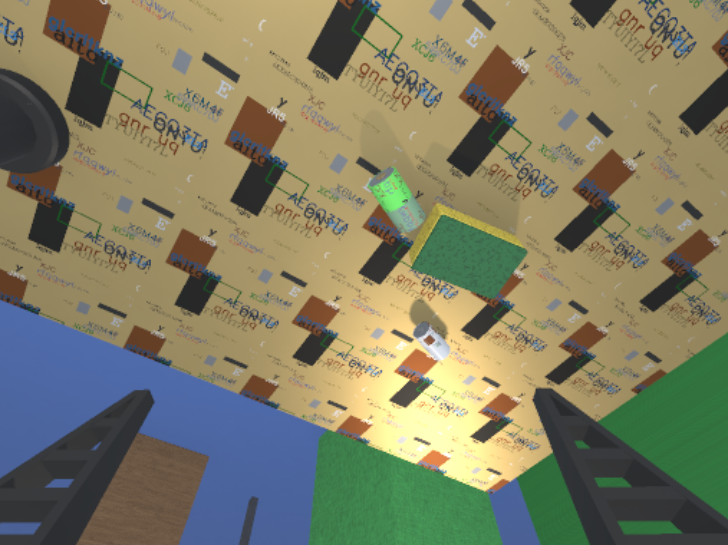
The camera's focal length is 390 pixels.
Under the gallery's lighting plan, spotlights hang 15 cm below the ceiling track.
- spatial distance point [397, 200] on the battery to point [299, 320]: 21.3 cm
